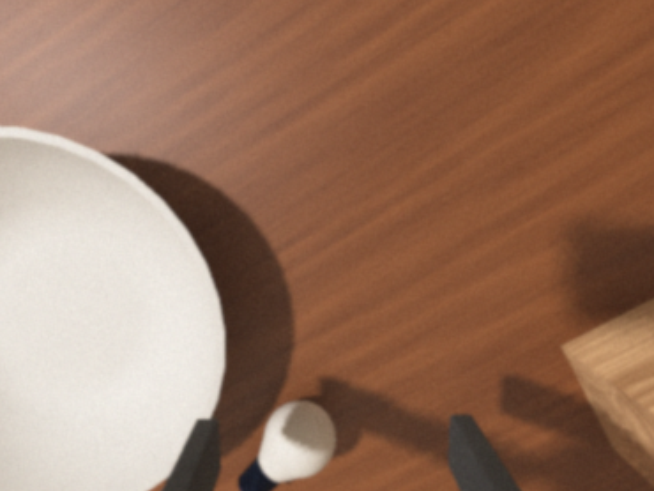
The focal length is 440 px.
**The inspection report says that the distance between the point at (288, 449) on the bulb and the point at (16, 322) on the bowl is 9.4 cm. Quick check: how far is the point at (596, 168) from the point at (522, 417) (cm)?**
8.3

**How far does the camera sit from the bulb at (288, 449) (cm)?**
12.6

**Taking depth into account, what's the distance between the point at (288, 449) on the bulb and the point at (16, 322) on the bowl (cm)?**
9.4

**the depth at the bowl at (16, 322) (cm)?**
13.7

